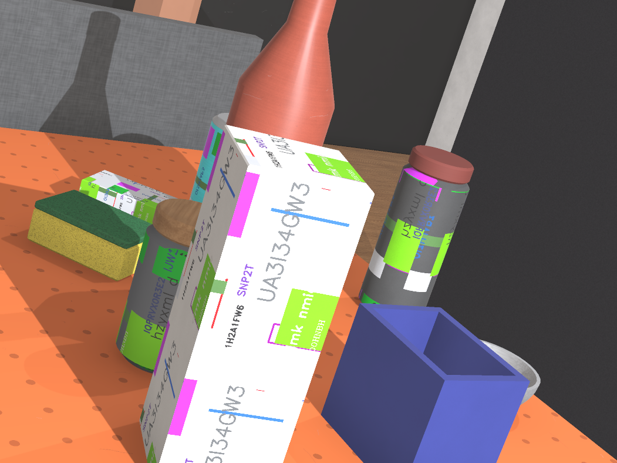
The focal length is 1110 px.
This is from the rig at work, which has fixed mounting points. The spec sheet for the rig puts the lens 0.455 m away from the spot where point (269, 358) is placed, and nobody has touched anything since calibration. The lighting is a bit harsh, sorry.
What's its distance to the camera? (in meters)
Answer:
0.455 m.
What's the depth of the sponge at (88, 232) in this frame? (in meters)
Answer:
About 0.651 m.
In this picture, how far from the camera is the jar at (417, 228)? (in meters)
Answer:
About 0.698 m.
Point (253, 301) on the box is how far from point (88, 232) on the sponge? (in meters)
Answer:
About 0.235 m.
